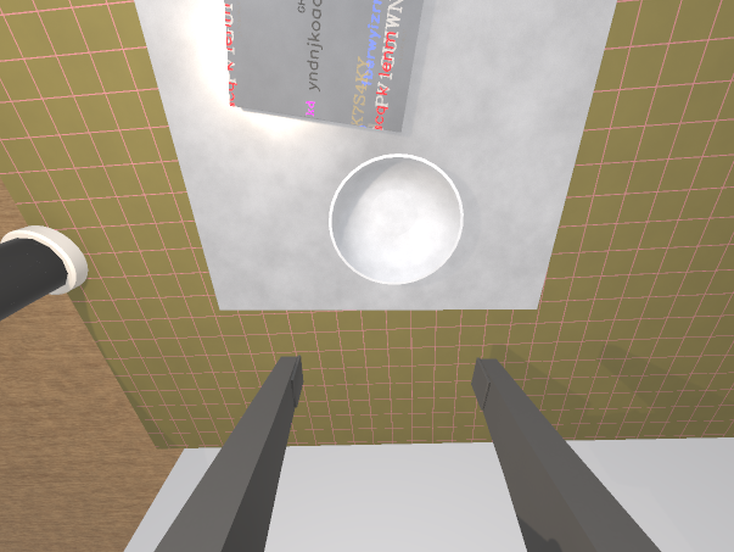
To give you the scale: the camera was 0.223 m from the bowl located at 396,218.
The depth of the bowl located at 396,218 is 0.223 m.
